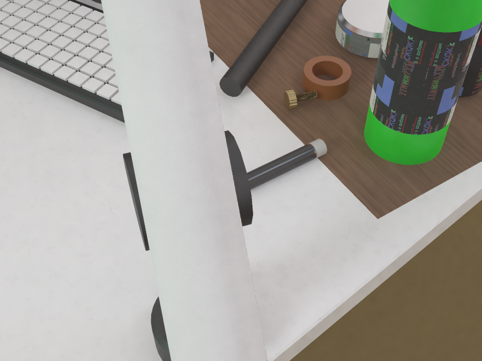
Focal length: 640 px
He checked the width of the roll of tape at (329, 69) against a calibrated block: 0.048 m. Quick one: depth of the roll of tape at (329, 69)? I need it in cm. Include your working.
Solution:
Physical size ~ 4.8 cm (as stated)
Opposite edges: (303, 74), (349, 81)
Apparent size = sqrt((349 - 303)**2 + (81 - 74)**2) = 47 px
Depth = focal length * physical size / apparent size = 640 * 4.8 / 47 = 65.4 cm
